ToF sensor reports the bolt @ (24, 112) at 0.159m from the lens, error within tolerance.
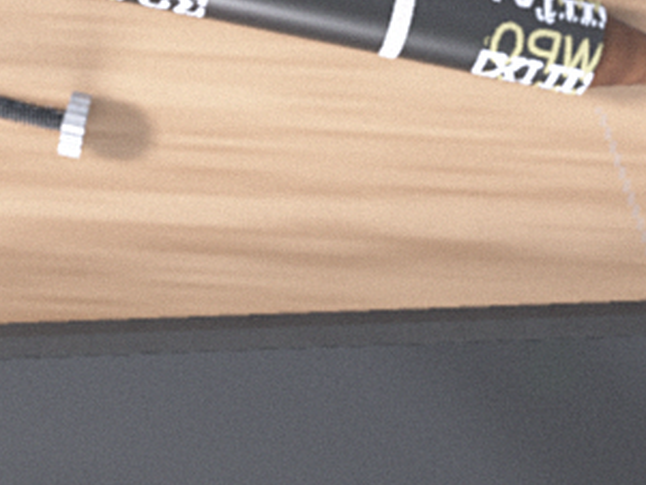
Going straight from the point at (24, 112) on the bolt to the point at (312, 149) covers 0.034m.
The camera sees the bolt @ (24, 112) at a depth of 0.159m.
